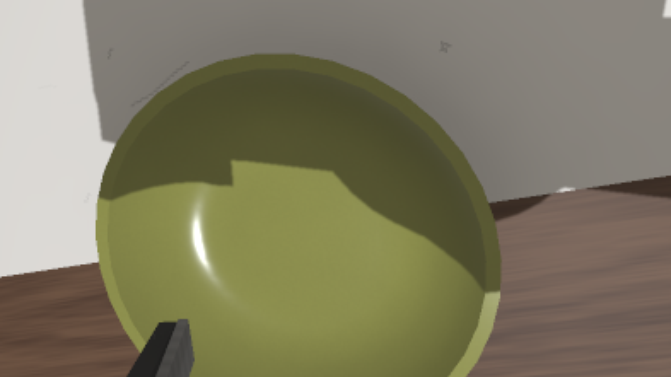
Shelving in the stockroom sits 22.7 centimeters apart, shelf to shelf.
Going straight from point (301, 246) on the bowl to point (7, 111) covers 8.4 centimeters.
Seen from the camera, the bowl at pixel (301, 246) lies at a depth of 15.5 centimeters.
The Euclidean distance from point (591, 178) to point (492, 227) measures 2.9 centimeters.
